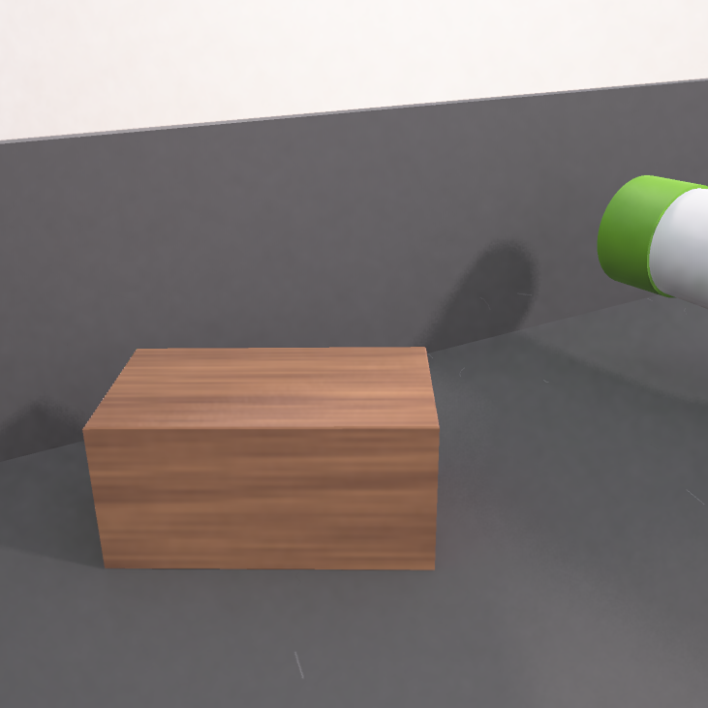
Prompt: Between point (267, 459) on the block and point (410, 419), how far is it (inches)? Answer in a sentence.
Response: I get 1in.

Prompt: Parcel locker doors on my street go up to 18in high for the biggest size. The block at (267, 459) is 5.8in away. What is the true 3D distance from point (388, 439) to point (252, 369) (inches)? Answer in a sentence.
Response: I get 1.5in.

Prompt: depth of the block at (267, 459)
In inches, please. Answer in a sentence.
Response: No need to estimate: it's 5.8in.

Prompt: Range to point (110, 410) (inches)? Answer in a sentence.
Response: The depth is 6in.

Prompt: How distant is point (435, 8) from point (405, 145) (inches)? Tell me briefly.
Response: Straight line: 107in.

